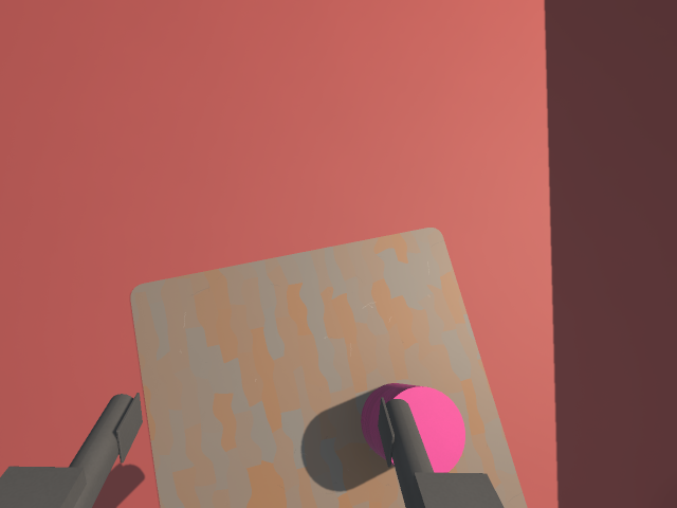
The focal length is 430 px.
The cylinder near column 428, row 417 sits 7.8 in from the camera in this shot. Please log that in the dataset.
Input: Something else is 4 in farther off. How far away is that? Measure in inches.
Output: 11.8 in
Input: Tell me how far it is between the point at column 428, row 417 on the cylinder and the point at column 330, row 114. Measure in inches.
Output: 7.1 in
